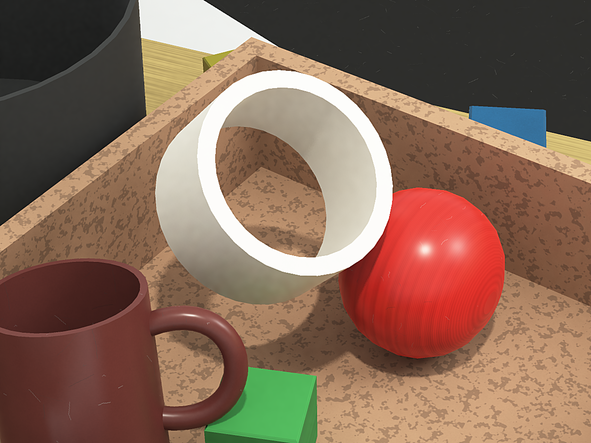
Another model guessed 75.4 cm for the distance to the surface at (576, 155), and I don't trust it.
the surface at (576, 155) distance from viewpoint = 83.3 cm
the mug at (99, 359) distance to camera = 58.3 cm
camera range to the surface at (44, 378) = 58.2 cm
